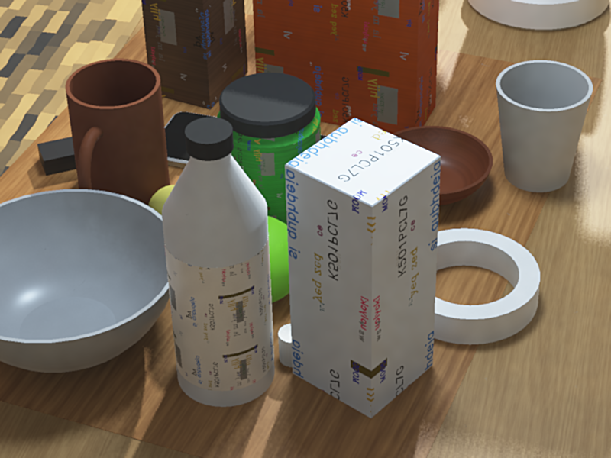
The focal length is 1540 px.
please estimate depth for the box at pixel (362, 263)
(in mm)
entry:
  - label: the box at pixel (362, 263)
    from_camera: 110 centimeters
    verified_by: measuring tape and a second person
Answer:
1100mm.
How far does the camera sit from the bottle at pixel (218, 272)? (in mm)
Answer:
~1119mm.
